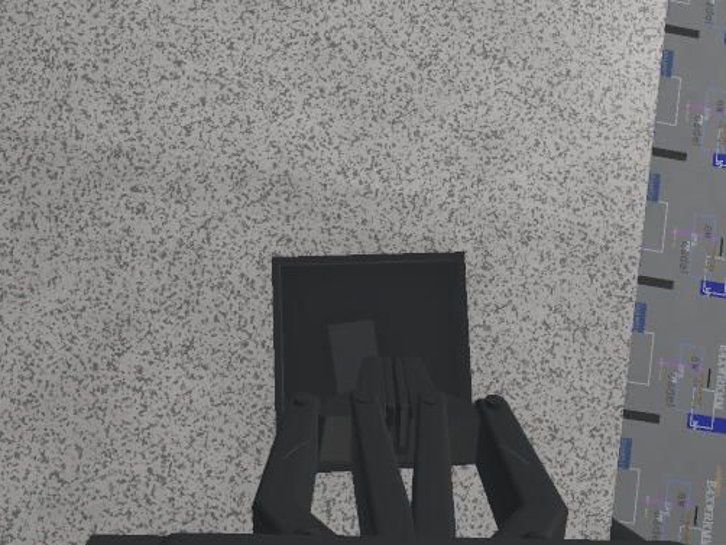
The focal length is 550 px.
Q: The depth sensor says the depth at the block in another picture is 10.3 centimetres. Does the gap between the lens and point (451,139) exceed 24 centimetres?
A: yes
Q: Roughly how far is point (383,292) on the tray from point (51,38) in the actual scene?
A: I get 27.1 centimetres.
